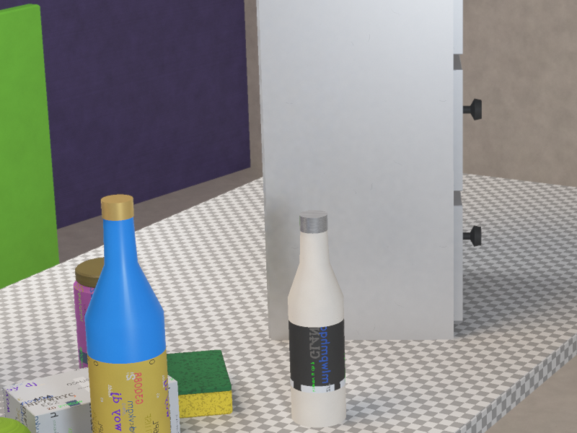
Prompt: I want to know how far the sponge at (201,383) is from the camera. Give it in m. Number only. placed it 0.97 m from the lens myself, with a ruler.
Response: 0.97

